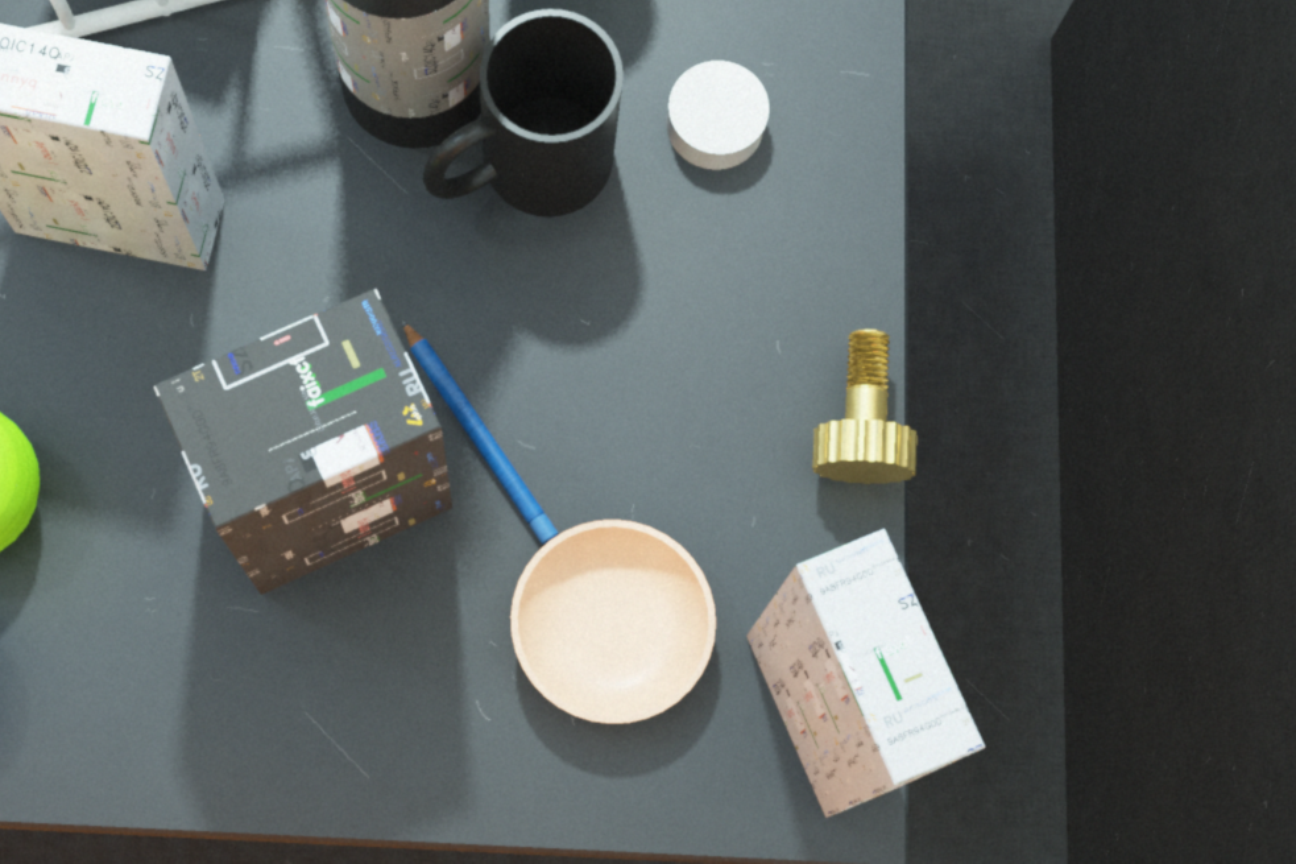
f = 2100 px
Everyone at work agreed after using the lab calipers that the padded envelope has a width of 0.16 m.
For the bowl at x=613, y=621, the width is 0.09 m.
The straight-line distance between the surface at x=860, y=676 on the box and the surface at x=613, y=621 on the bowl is 0.21 m.
